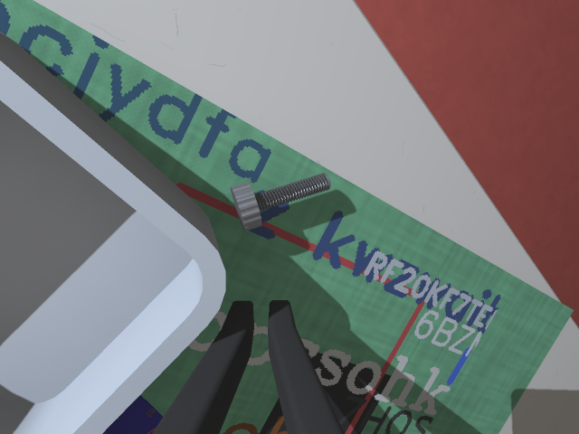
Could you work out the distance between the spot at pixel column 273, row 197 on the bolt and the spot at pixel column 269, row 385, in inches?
4
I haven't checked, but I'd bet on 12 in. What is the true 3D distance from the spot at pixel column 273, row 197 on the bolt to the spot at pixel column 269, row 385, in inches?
4
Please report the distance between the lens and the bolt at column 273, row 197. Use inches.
5.4
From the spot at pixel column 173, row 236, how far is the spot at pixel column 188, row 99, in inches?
2.5
